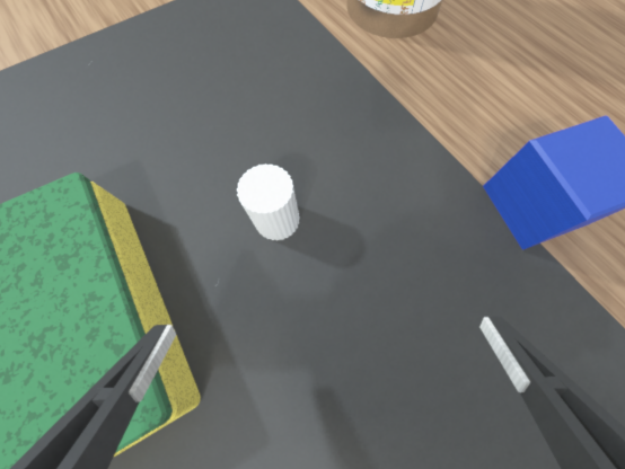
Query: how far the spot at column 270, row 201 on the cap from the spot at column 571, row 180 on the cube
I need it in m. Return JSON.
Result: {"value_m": 0.12}
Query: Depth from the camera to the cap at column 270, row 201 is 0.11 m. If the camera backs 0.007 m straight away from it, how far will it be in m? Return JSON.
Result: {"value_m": 0.117}
